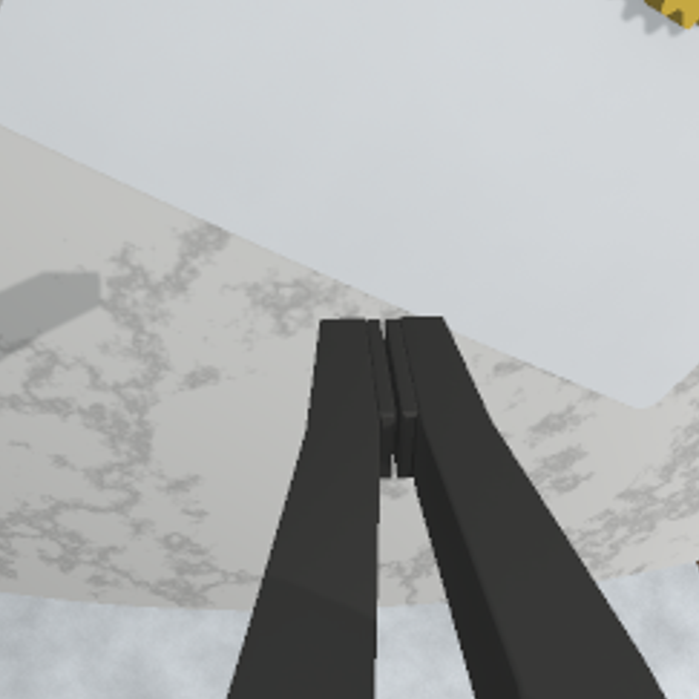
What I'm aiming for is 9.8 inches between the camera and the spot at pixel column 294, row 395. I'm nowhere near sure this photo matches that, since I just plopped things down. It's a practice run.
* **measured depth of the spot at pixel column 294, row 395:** 10.4 inches.
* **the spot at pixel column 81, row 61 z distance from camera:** 6.5 inches.
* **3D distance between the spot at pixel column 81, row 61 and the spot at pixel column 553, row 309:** 7.3 inches.
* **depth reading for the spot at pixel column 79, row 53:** 6.4 inches.
